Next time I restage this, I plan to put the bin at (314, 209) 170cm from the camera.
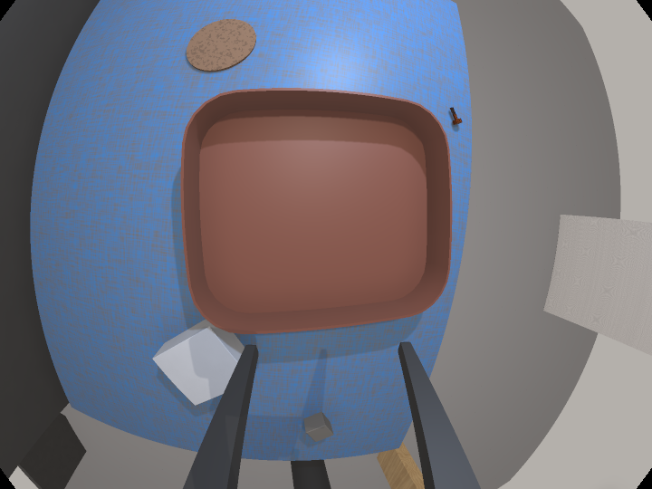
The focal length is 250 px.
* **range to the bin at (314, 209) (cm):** 27
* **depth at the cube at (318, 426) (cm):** 28
